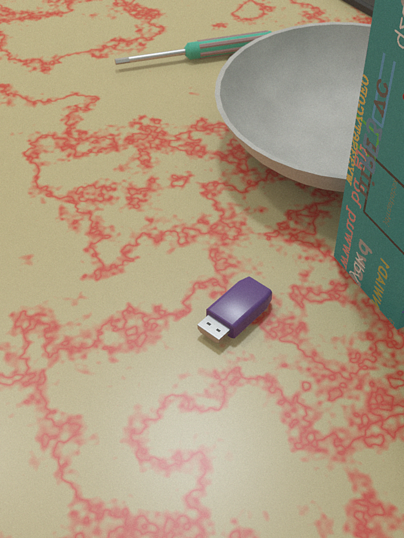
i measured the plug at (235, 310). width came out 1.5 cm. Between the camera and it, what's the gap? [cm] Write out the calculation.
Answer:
Real size = 1.5 cm, as given
Endpoints: (221, 295), (248, 325)
Size in pixels = sqrt((248 - 221)^2 + (325 - 295)^2) = 40 px
Focal length: about 770 px
Distance from the camera = focal length * real size / size in pixels = 770 * 1.5 / 40 = 28.9 cm
